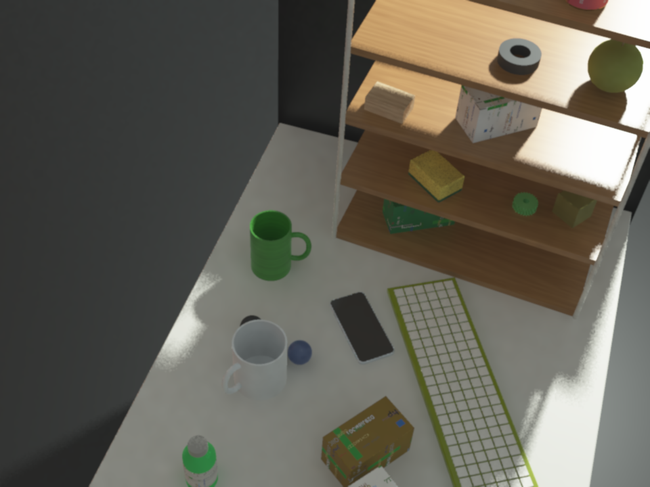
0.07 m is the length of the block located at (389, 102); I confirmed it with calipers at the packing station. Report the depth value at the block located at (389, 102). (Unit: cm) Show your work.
Real span ≈ 7.0 cm (given)
Endpoints: (367, 94), (411, 110)
Span in the image = √((411 - 367)² + (110 - 94)²) = 47 px
Focal length ≈ 950 px
Depth = focal length · real span / span in the image = 950 · 7.0 / 47 = 141.5 cm
